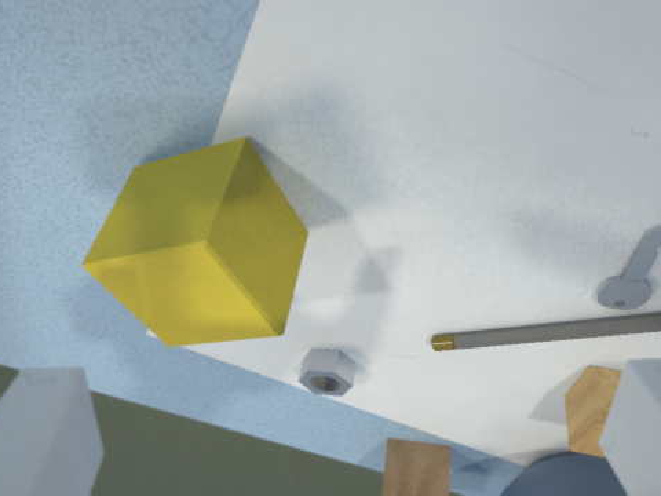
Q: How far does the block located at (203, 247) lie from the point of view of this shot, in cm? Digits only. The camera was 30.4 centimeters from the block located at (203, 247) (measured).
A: 30.4
